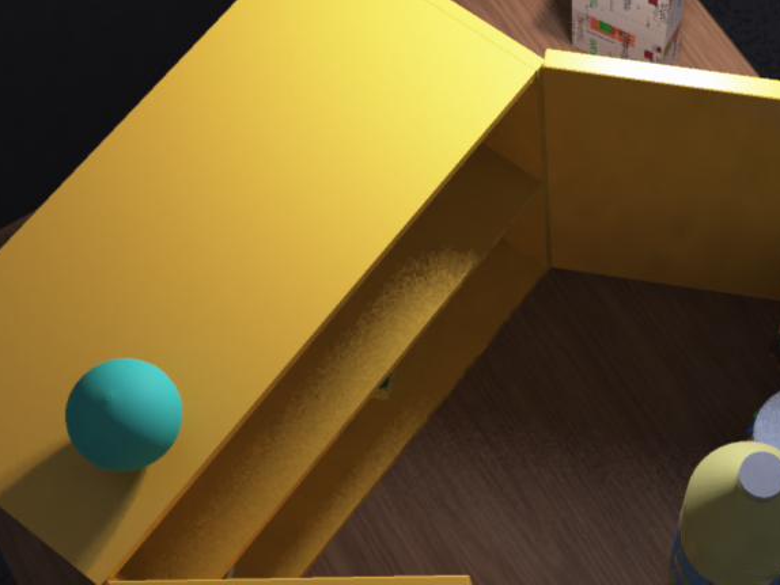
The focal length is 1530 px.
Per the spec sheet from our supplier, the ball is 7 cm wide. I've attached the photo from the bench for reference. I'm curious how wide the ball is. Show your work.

Real span = 7.0 cm (from the question)
No estimate is needed, so the answer is 7.0 cm.
